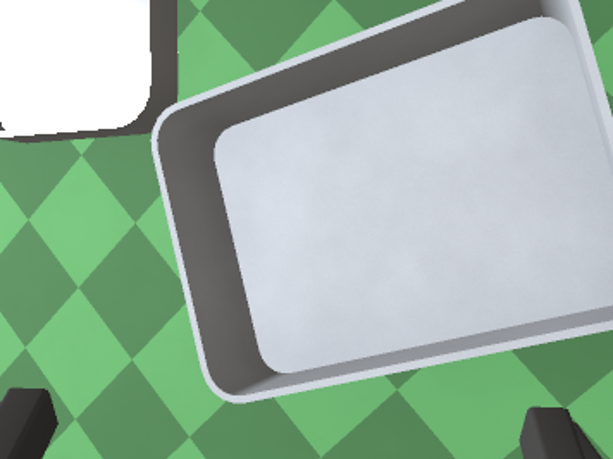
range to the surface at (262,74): 11 inches.
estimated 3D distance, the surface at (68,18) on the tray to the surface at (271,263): 7 inches.
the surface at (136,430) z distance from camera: 14 inches.
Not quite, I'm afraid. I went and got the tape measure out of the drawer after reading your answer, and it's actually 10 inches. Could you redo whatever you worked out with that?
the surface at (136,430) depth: 10 inches.
